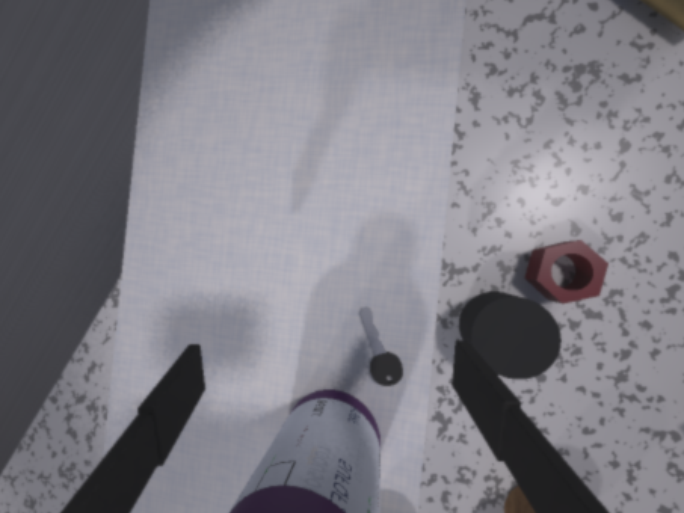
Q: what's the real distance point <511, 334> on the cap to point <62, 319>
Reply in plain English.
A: The direct distance between point <511, 334> on the cap and point <62, 319> works out to 82.8 cm.
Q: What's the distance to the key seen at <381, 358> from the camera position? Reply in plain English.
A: The z-distance from the camera to the key seen at <381, 358> is 21.1 cm.
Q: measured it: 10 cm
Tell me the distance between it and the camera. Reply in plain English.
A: The depth at the key seen at <381, 358> is 10 cm.
